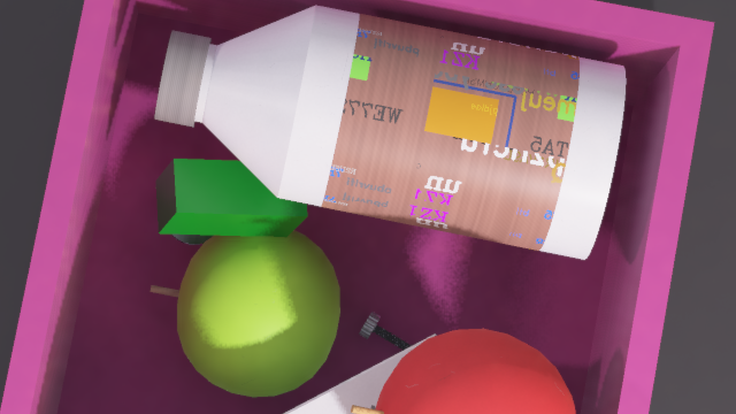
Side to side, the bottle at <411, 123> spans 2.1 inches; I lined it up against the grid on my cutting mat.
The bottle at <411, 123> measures 2.1 inches across.
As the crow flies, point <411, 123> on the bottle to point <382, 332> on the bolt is 4.4 inches.
